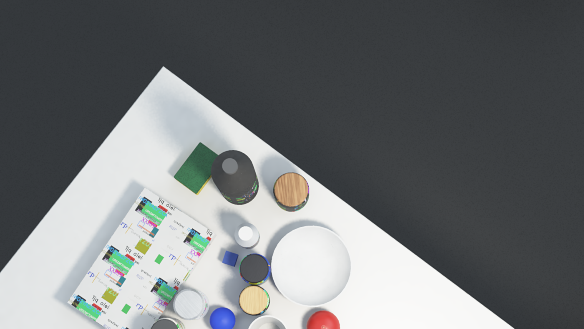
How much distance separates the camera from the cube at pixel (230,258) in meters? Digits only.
2.3
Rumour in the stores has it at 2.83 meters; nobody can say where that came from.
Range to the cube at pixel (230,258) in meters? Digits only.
2.3
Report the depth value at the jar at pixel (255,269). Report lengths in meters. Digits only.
2.22
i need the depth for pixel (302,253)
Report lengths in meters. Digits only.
2.32
